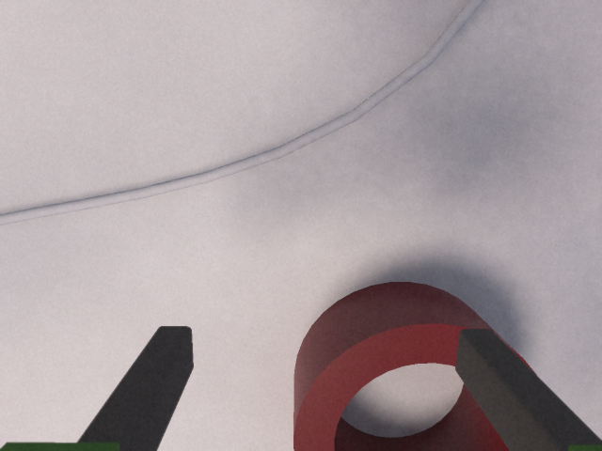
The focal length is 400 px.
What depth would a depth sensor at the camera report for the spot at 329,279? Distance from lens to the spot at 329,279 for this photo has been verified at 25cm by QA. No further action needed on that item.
25cm
